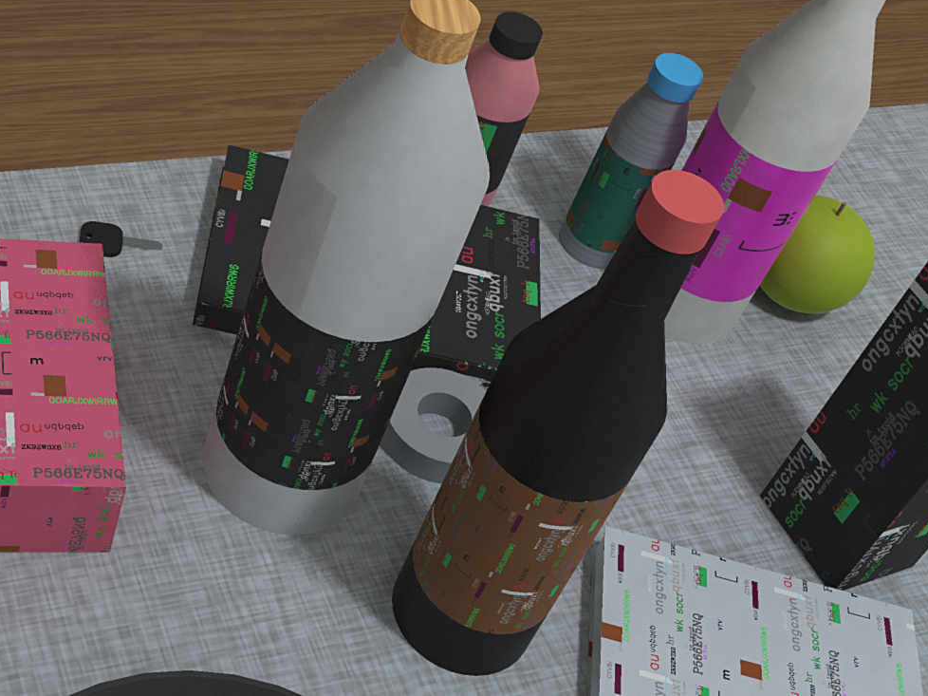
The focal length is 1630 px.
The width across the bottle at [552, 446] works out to 7 cm.
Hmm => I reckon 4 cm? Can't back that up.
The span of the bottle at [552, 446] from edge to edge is 7 cm.
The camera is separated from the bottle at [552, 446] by 70 cm.
